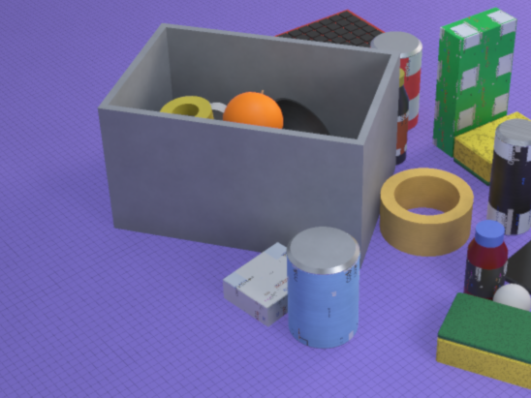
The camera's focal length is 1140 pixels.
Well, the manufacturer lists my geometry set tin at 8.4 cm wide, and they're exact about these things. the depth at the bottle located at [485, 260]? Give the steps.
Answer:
Physical size ≈ 4.1 cm
Edge pixels: (466, 257), (505, 262)
Apparent size = √((505 − 466)² + (262 − 257)²) = 39 px
Depth = focal length × physical size / apparent size = 1140 × 4.1 / 39 = 119.8 cm
